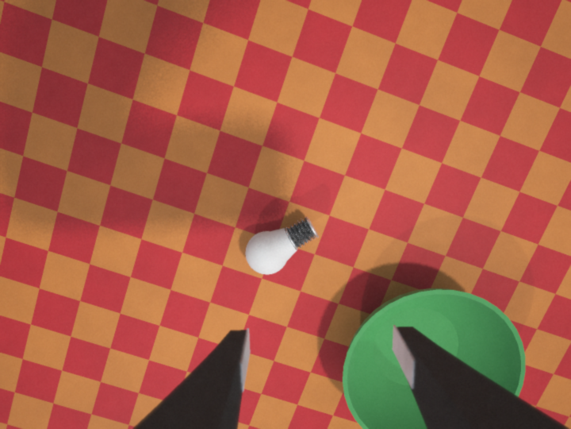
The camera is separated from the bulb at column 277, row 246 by 23.5 centimetres.
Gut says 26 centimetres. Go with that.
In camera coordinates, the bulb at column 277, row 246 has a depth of 23.5 centimetres.
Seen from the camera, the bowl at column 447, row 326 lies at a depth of 27 centimetres.
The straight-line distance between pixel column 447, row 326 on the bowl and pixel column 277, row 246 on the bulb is 14.3 centimetres.
